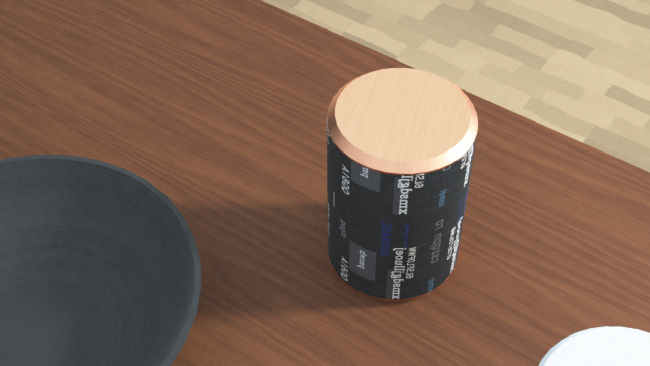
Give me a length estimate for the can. It measures roughly 0.13 meters.
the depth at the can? It's roughly 0.43 meters from the lens.
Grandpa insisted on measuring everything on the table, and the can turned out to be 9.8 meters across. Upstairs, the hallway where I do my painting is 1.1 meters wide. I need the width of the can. About 0.07 meters, going by the photo. Is 9.8 meters a typo?
